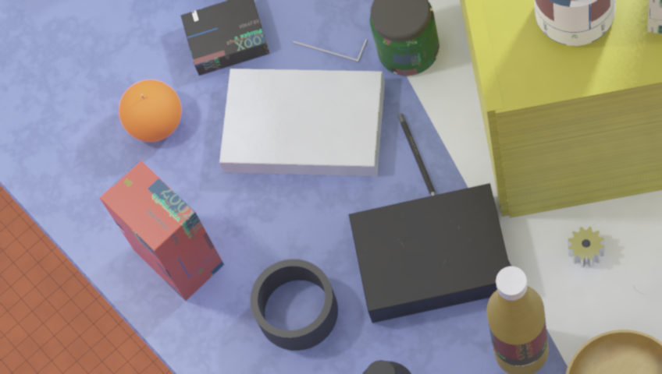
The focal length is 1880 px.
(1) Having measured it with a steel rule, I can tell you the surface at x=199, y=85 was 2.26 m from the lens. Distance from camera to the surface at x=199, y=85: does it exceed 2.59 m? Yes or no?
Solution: no
